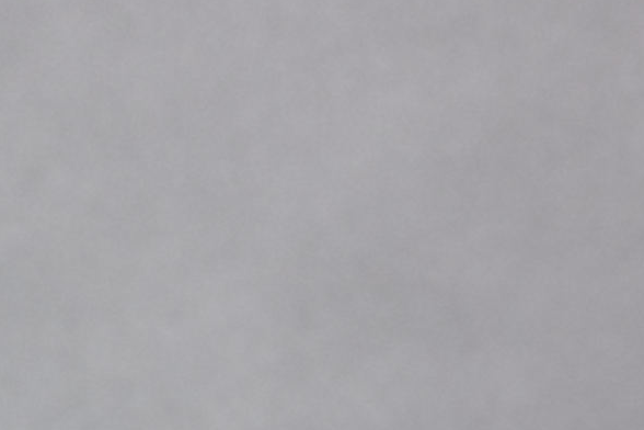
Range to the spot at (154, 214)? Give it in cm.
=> 21.2 centimetres
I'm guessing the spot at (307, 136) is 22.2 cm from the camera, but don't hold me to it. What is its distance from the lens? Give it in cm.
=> 21.2 centimetres
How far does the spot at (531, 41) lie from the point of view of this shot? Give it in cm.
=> 21.3 centimetres
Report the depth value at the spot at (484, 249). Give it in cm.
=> 22.9 centimetres
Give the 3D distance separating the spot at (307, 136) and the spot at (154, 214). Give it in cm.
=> 3.3 centimetres
